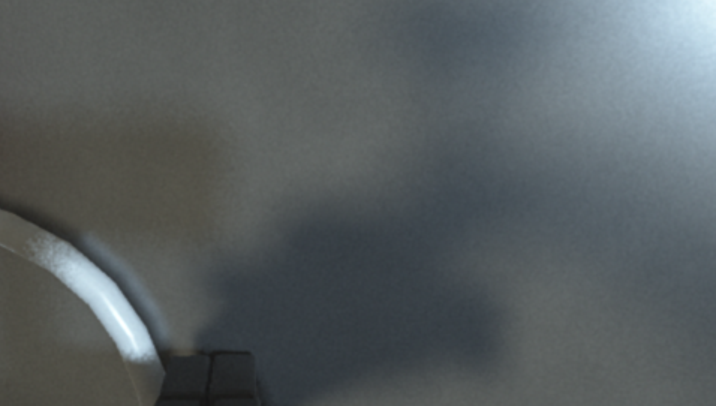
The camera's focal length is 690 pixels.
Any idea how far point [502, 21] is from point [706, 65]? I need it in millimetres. 31 mm.
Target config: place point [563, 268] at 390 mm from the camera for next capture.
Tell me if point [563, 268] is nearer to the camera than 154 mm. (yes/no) Yes.
